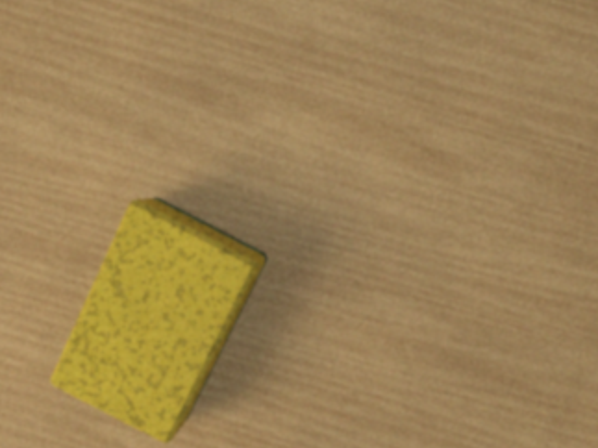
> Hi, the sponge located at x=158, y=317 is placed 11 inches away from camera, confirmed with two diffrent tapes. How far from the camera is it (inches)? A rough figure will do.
11
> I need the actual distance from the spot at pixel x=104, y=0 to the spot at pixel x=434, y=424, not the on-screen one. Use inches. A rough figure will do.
10
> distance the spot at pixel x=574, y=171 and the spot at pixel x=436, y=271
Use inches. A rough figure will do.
3
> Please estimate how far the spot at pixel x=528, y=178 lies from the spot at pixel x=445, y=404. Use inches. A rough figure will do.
4
